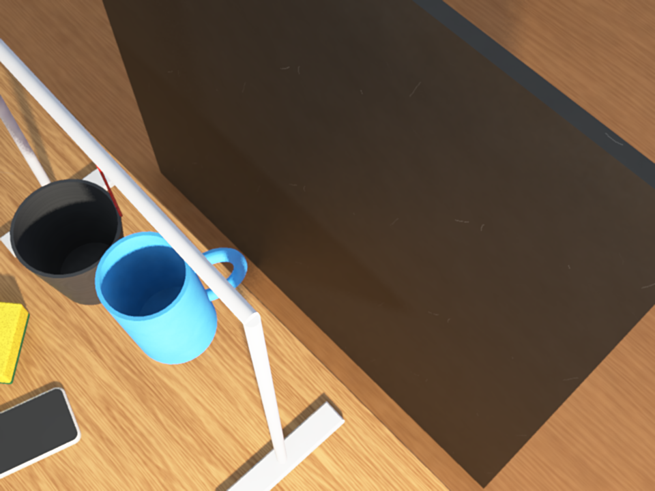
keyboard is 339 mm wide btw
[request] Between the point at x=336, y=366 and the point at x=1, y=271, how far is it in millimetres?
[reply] 923 mm
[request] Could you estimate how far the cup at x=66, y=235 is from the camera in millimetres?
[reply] 794 mm
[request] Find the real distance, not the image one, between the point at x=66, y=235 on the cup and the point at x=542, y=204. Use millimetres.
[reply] 459 mm
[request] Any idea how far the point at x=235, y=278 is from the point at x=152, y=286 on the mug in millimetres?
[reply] 73 mm
